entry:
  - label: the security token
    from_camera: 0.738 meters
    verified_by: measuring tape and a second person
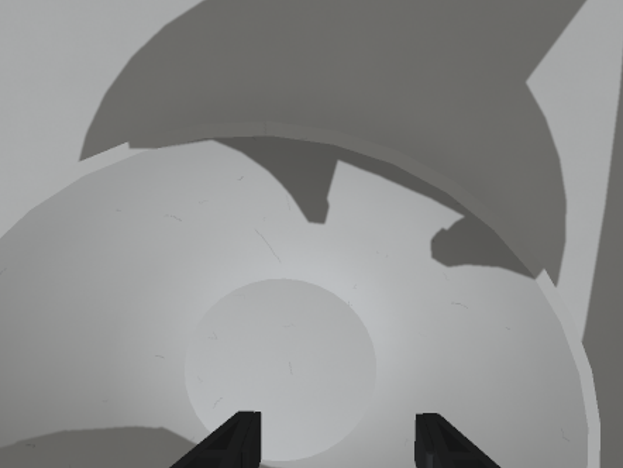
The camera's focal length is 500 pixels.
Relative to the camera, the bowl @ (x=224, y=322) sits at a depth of 0.169 meters.
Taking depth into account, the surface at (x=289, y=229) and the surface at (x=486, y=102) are 0.077 meters apart.
